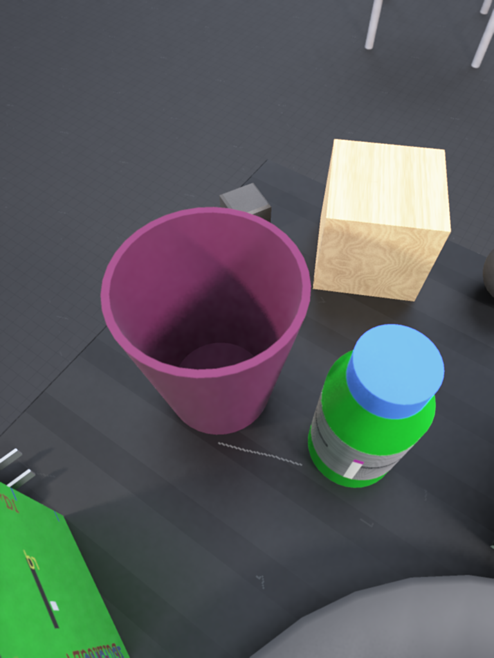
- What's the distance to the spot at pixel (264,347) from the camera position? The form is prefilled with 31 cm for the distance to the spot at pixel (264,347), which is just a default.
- around 24.1 cm
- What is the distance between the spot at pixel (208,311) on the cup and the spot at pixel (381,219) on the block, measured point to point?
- around 9.6 cm
